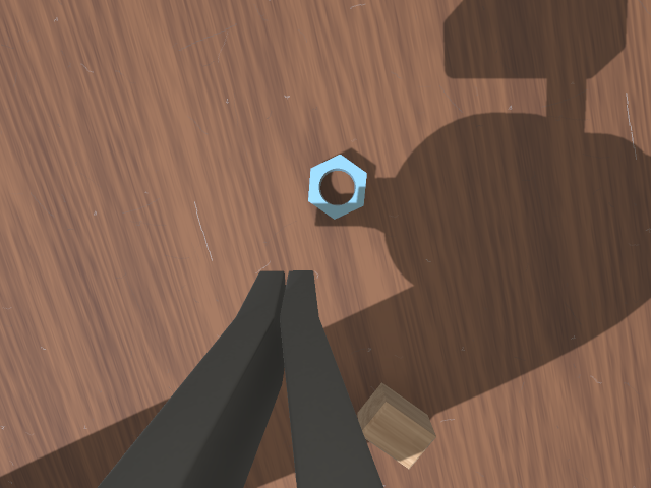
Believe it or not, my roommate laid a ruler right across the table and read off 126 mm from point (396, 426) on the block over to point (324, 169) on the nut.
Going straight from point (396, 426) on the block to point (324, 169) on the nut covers 126 mm.
